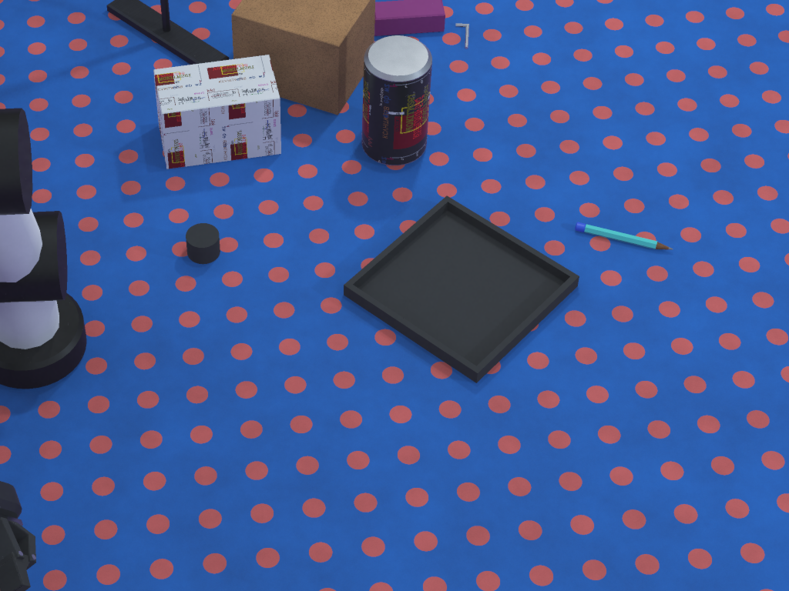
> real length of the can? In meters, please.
0.13 metres
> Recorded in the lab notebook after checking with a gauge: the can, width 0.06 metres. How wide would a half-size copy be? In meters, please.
0.03 metres
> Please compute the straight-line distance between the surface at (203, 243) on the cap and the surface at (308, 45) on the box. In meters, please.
0.23 metres
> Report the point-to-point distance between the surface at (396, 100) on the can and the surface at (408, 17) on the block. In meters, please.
0.2 metres
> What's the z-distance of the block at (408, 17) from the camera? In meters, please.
1.72 metres
